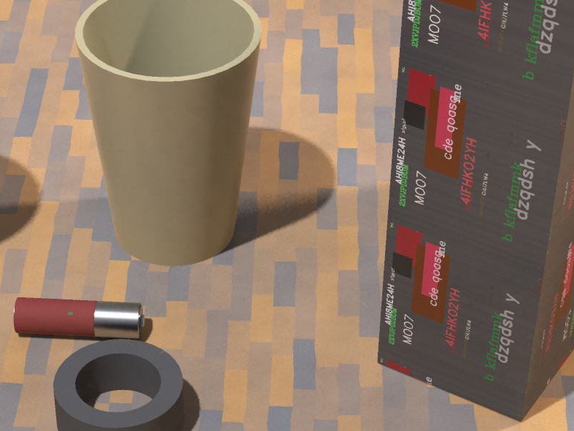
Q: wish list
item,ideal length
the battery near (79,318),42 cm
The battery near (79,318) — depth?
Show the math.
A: Physical span ≈ 5.2 cm
Endpoints: (13, 314), (145, 321)
Apparent span = sqrt((145 - 13)^2 + (321 - 314)^2) = 132 px
Focal length ≈ 1730 px
Depth = focal length * physical span / apparent span = 1730 * 5.2 / 132 = 68.2 cm
